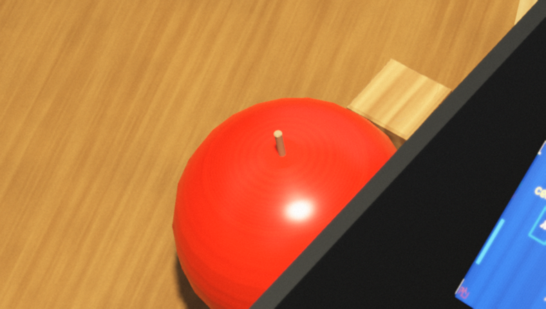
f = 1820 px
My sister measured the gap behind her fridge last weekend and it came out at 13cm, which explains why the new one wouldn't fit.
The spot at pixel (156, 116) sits 66.9cm from the camera.
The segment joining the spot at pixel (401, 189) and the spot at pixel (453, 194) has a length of 3.4cm.
